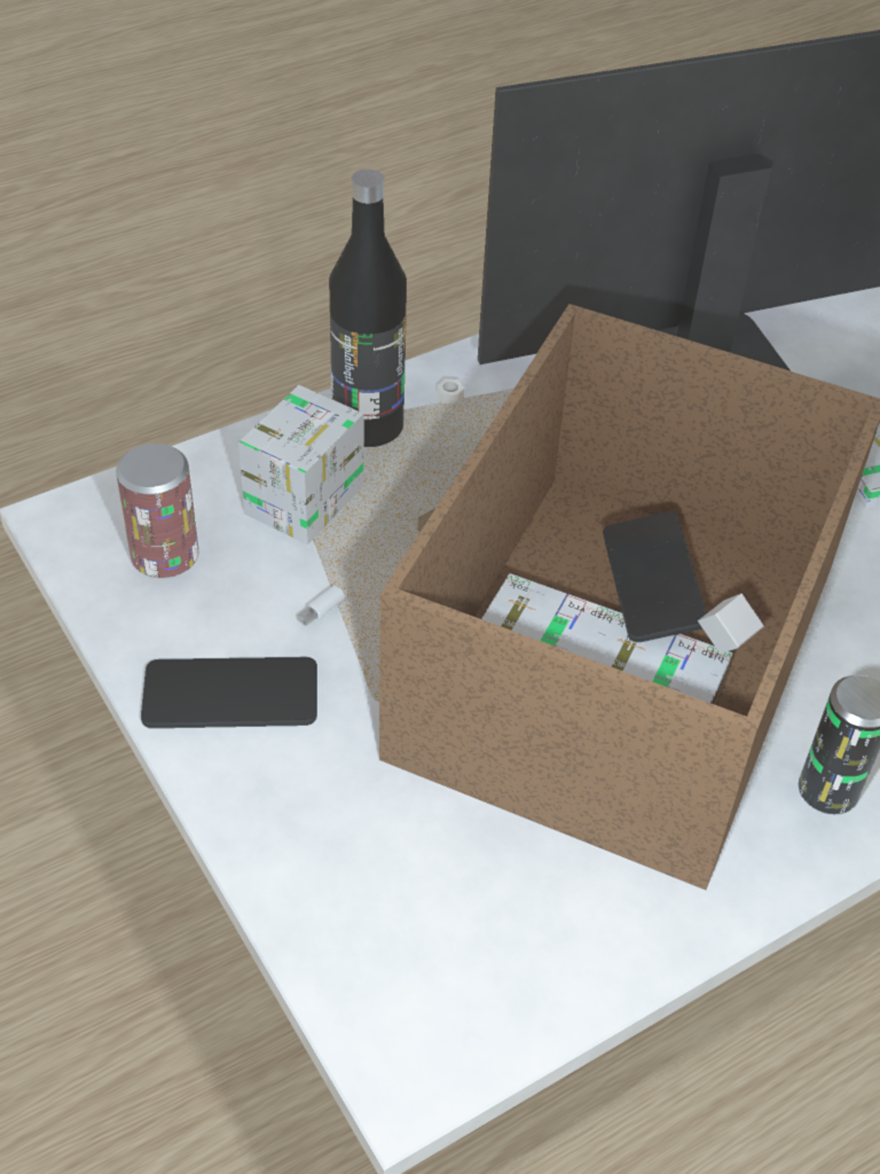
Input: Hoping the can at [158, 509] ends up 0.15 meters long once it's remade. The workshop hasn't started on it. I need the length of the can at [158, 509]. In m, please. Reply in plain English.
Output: It's about 0.13 meters long.
